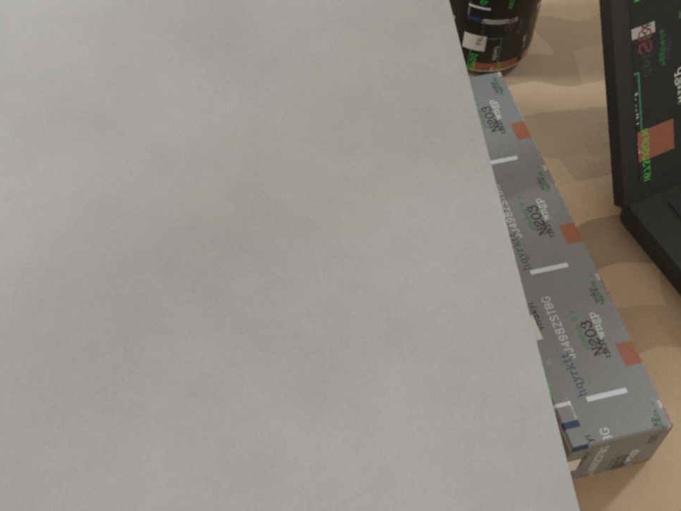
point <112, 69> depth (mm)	285
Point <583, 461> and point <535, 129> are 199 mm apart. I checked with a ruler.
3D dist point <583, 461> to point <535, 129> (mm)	199
